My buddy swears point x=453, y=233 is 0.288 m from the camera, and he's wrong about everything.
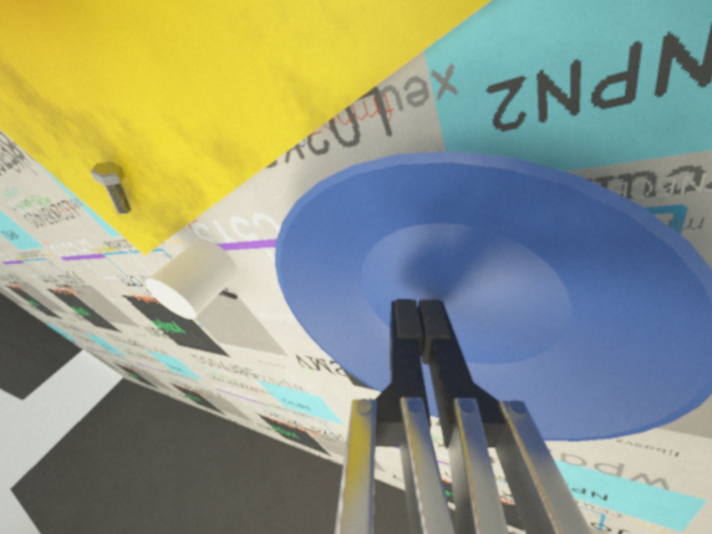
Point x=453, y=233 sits 0.114 m from the camera.
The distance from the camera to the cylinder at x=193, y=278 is 0.186 m.
